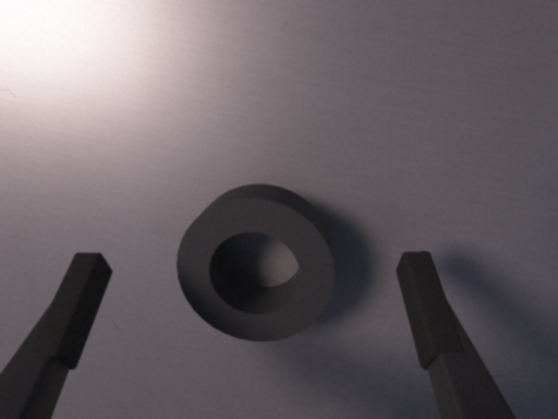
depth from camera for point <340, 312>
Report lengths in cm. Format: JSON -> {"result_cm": 14.6}
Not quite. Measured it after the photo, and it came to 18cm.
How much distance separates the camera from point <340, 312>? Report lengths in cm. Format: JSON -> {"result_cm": 18}
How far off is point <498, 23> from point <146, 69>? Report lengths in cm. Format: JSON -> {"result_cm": 14.1}
